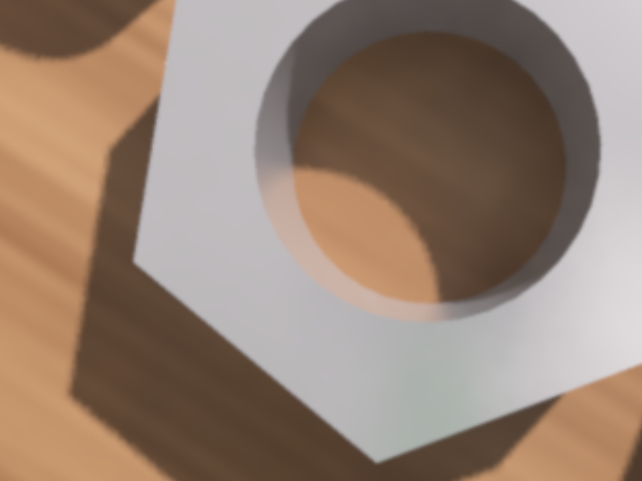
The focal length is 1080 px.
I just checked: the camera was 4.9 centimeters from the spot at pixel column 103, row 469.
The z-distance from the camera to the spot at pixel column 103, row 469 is 4.9 centimeters.
